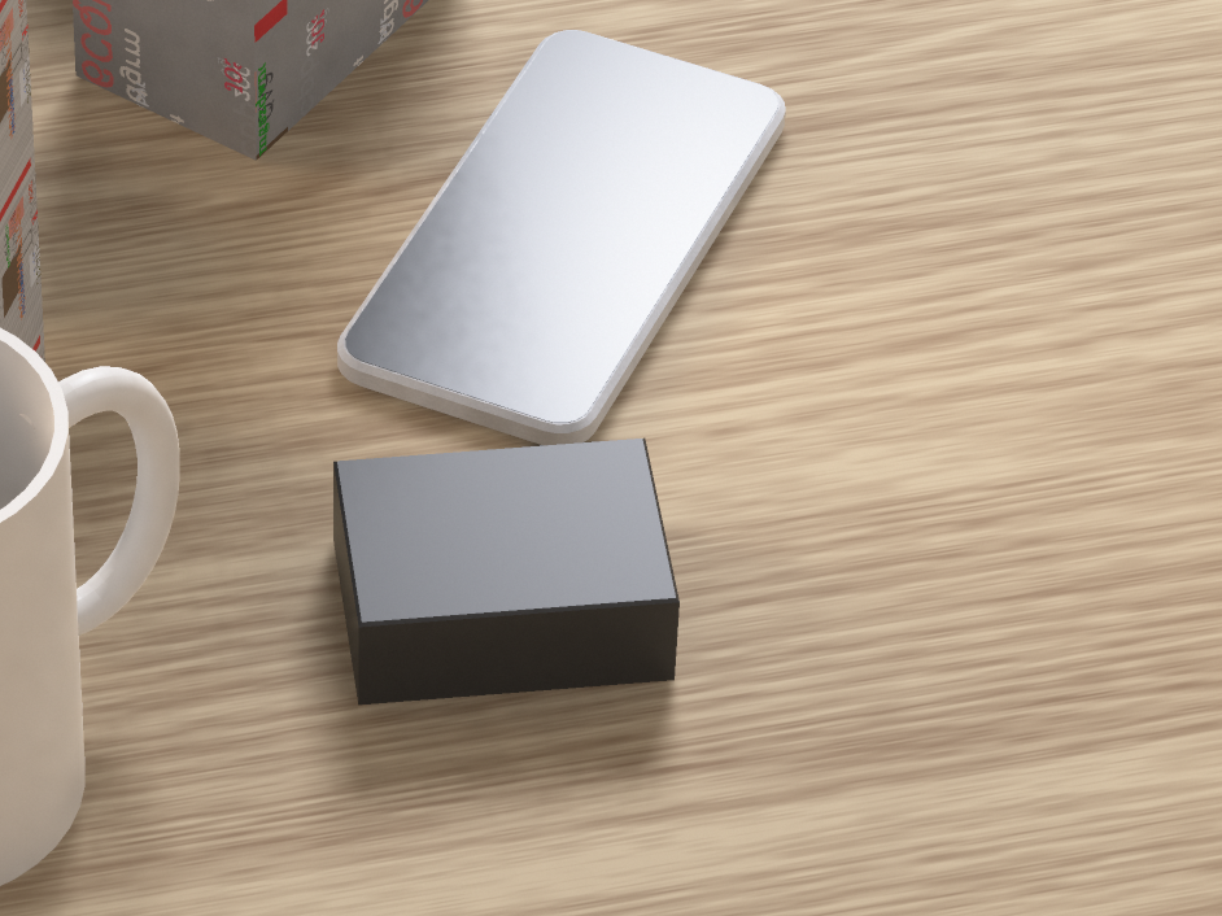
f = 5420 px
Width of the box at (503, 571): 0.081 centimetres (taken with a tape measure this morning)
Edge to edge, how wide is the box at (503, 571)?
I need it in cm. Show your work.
0.081 centimetres can't be right, so I'll go by the picture.
Distance from the camera ~ 126.9 cm
Endpoints: (341, 583), (669, 557)
Size in pixels = sqrt((669 - 341)**2 + (583 - 557)**2) = 329 px
True size = distance from the camera * size in pixels / focal length = 126.9 * 329 / 5420 = 7.7 cm
